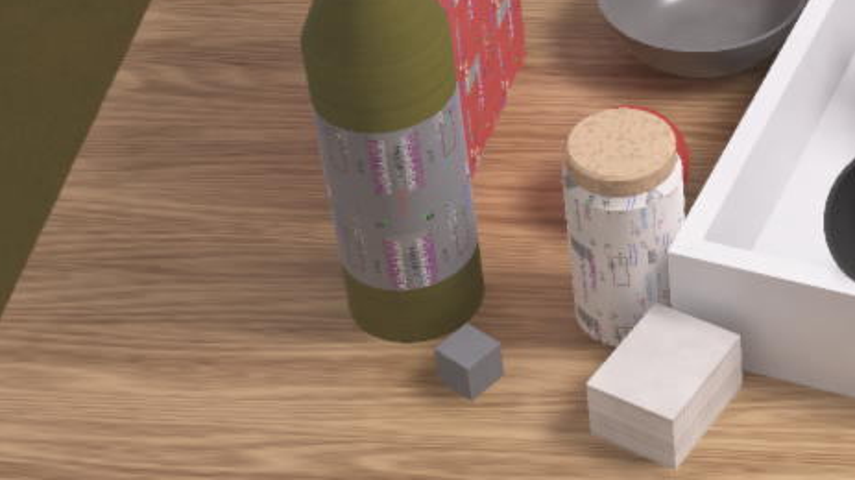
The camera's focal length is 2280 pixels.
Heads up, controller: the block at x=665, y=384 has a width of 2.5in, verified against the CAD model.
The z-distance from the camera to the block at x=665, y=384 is 46.1in.
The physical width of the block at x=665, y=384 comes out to 2.5in.
